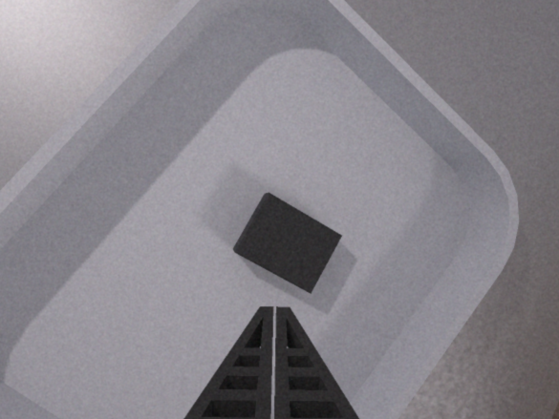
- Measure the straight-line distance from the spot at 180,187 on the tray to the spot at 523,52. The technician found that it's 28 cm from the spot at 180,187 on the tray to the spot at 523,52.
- 28 cm.
